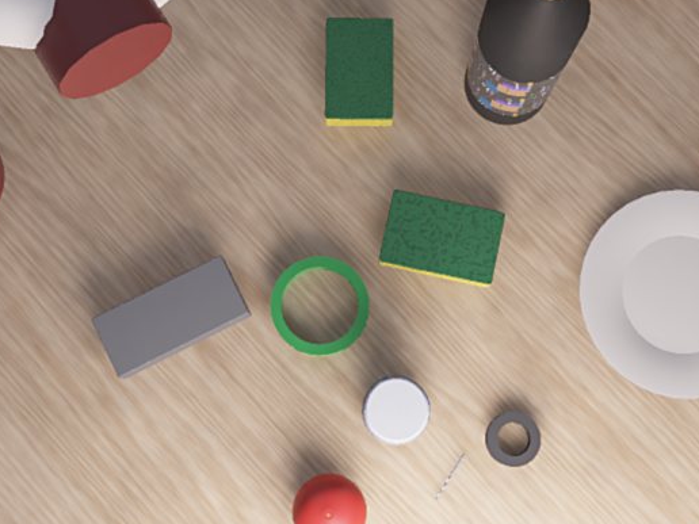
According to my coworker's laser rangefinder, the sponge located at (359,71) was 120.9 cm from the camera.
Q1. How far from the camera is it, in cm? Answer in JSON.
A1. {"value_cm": 120.9}

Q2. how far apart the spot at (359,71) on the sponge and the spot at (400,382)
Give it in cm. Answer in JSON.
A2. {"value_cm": 32.2}

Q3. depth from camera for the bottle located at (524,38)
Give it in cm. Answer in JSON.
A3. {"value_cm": 99.2}

